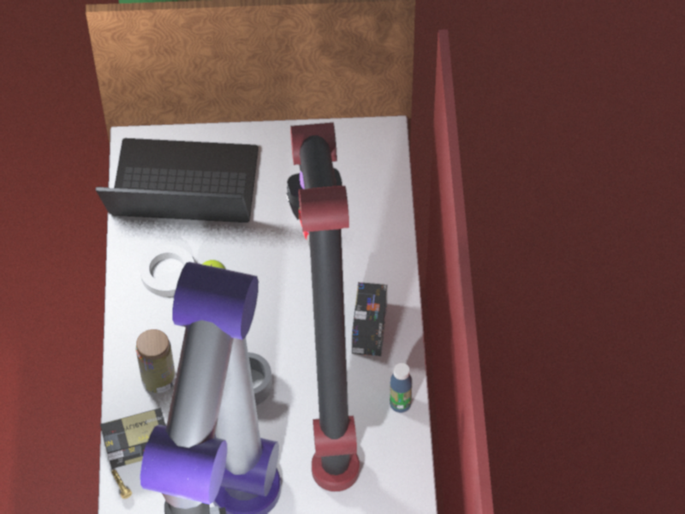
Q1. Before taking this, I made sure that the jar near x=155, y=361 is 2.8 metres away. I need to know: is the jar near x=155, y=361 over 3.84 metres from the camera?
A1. No.

